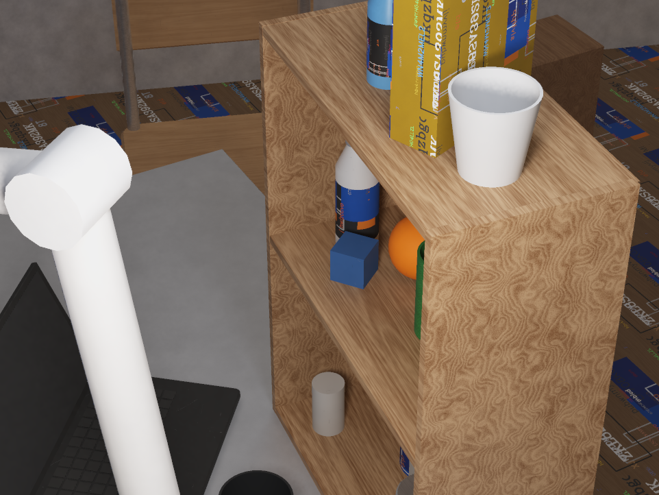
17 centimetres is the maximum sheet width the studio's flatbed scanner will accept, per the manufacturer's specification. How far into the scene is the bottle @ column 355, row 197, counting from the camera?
~169 centimetres
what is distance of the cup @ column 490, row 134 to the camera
~129 centimetres
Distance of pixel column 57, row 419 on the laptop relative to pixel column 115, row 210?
~54 centimetres
